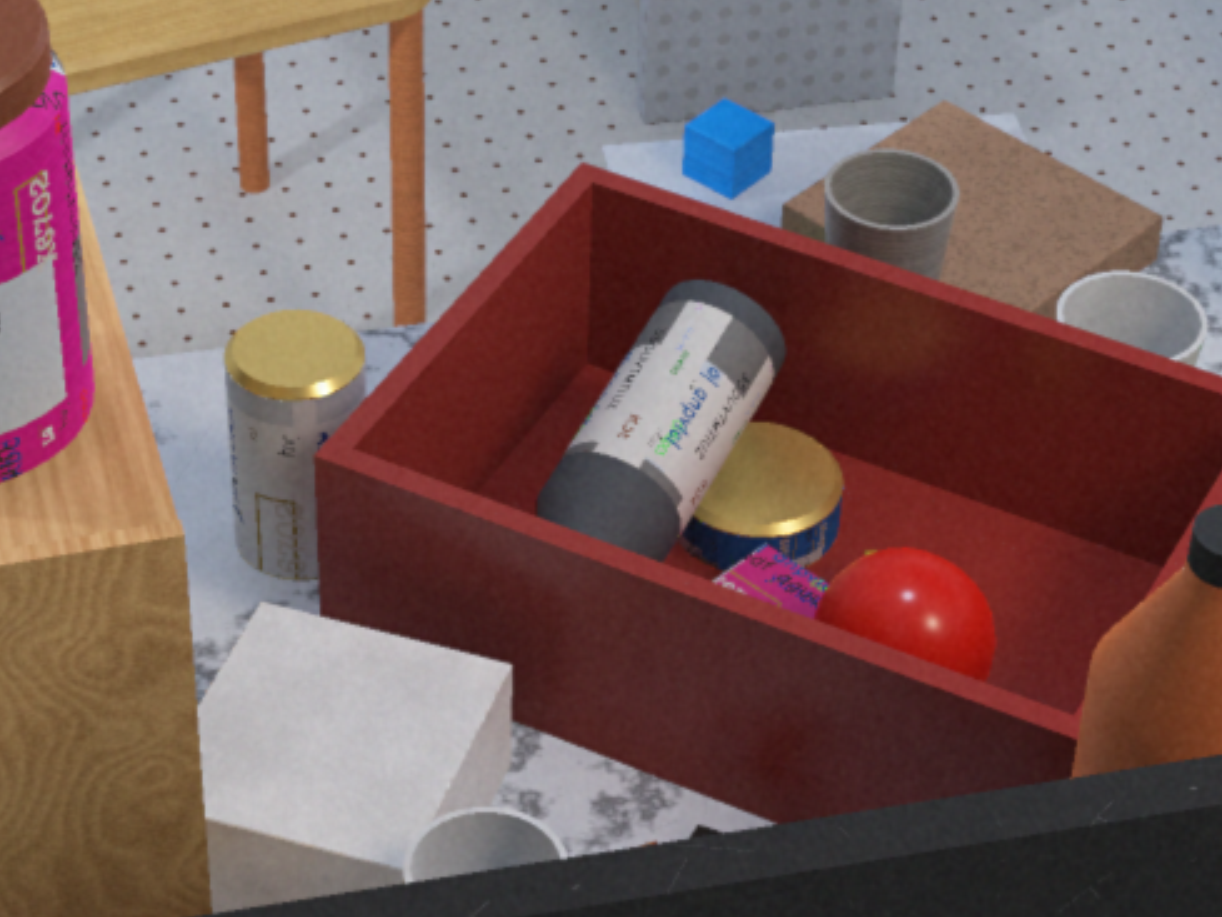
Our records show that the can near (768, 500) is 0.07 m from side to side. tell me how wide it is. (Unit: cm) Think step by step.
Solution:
Real size = 7.0 cm (your figure)
Answer: 7.0 cm
